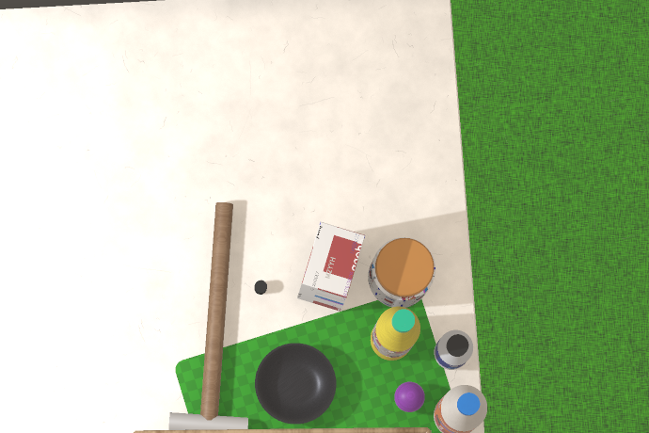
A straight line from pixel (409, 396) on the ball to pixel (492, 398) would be 2.3 ft long.
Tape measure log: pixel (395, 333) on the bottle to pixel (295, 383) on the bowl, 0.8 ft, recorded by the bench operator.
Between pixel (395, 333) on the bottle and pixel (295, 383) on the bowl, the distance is 0.8 ft.
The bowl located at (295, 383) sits 13.7 ft from the camera.
